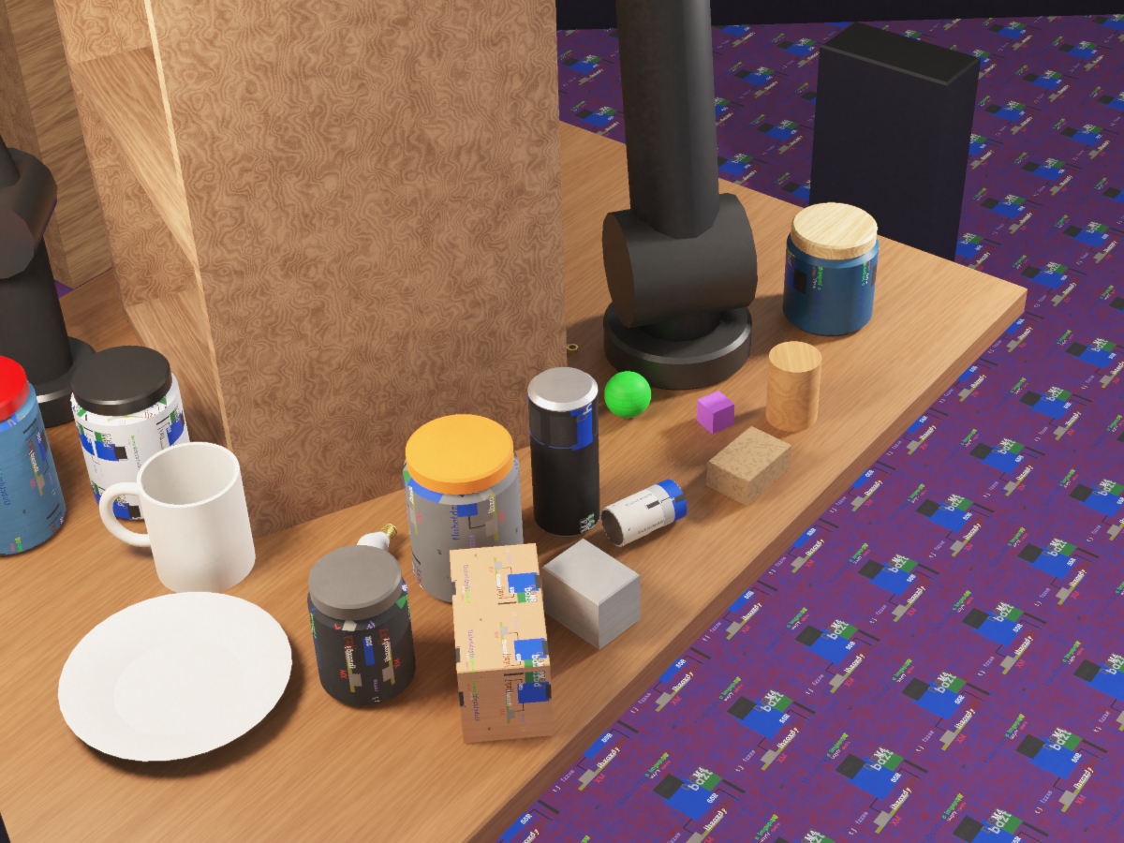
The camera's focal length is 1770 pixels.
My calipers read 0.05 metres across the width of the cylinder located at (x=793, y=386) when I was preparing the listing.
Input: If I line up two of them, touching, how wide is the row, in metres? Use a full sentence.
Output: Going by the figure you gave, it's 0.1 metres.
